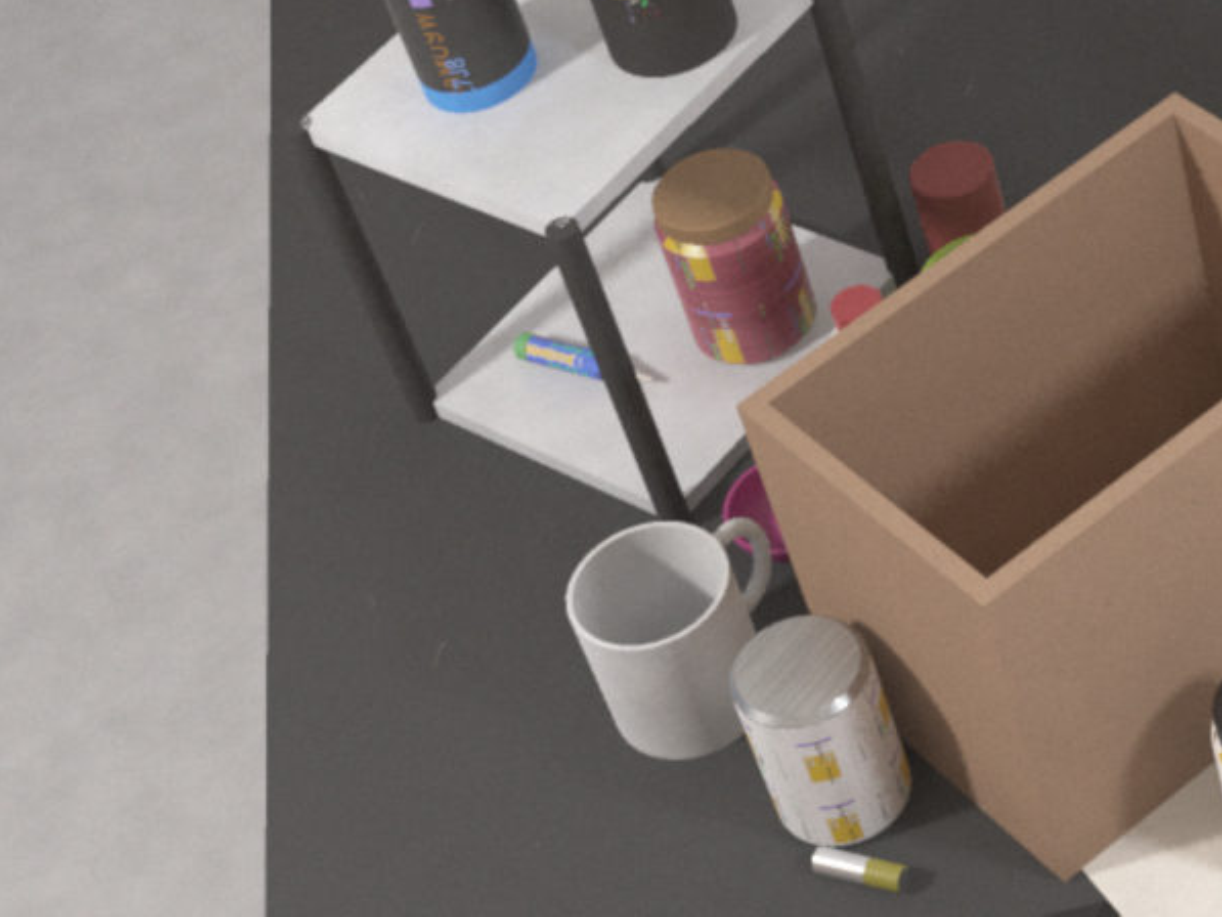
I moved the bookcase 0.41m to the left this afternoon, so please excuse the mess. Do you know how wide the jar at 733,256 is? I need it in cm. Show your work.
Depth: about 181.5 cm
Edge pixels: (672, 277), (794, 236)
Size in pixels = sqrt((794 - 672)^2 + (277 - 236)^2) = 129 px
Focal length: about 3040 px
True size = depth * size in pixels / focal length = 181.5 * 129 / 3040 = 7.7 cm
